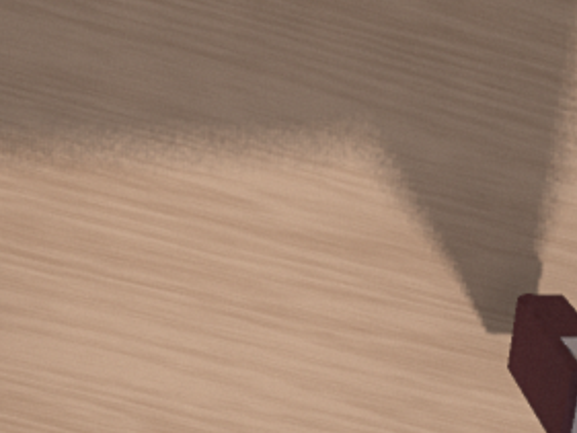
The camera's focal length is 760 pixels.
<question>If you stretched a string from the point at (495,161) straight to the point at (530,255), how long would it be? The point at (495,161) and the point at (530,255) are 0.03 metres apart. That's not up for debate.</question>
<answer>0.03 metres</answer>
